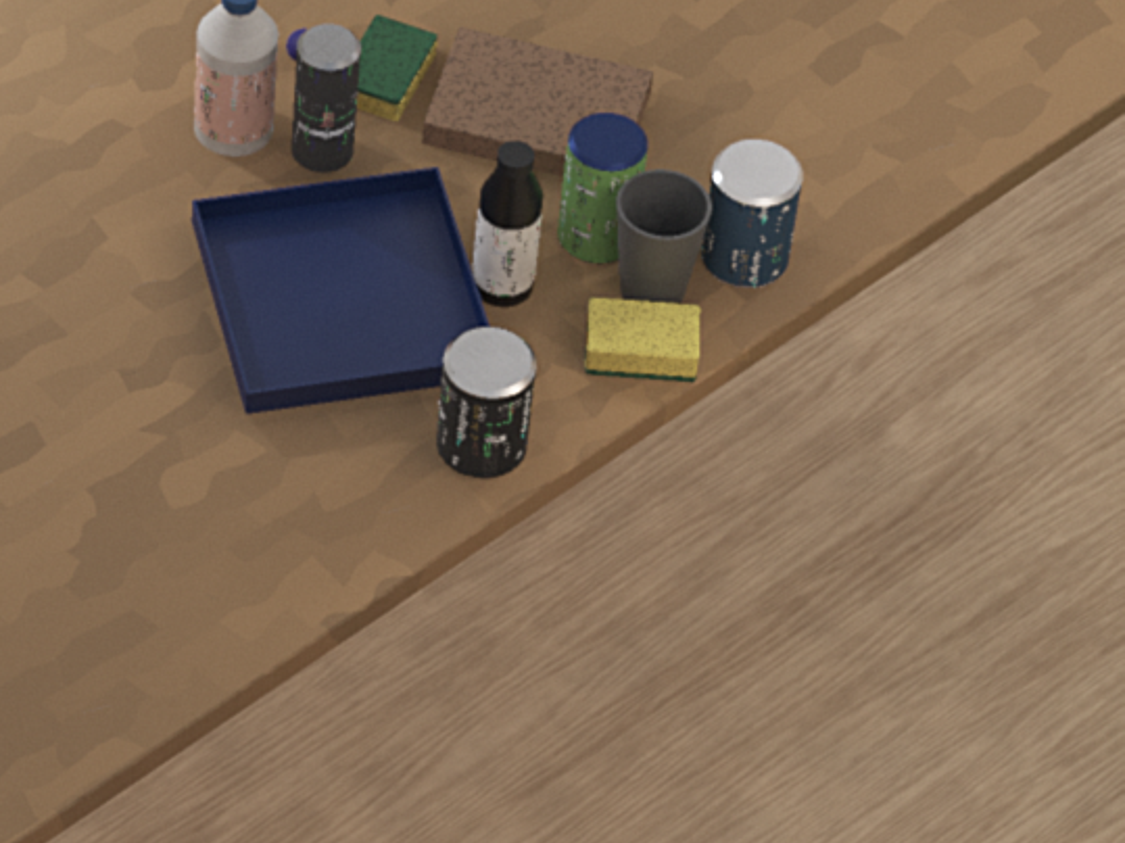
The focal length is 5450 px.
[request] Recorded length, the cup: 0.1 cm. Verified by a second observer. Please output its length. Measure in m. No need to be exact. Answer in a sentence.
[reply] 0.1 cm can't be right. It looks like about 0.1 meters.
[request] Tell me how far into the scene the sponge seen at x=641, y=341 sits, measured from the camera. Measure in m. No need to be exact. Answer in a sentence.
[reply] Its depth is about 4.5 meters.
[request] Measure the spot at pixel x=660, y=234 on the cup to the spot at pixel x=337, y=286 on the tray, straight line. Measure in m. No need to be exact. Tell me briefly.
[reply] Roughly 0.3 meters in a straight line.
